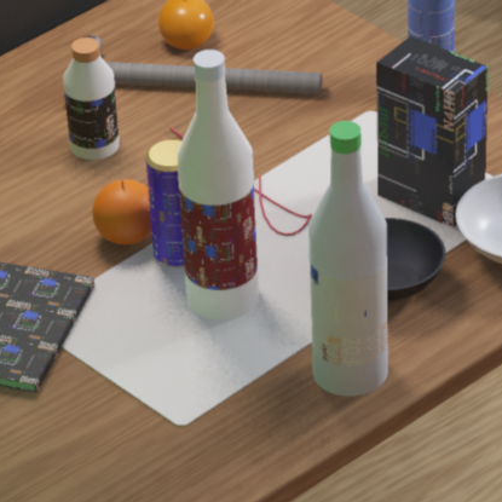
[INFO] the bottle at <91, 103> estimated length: 0.5 feet.
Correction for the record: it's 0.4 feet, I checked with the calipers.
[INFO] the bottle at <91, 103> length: 0.4 feet.
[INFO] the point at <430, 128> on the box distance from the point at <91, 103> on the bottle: 1.1 feet.
